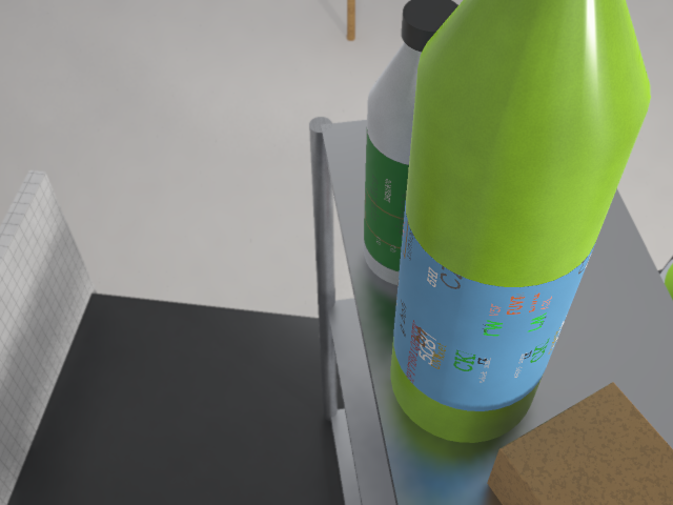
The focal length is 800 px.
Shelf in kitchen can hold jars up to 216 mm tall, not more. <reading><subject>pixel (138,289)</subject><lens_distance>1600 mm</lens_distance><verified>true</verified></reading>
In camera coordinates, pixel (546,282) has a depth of 268 mm.
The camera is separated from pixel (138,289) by 1600 mm.
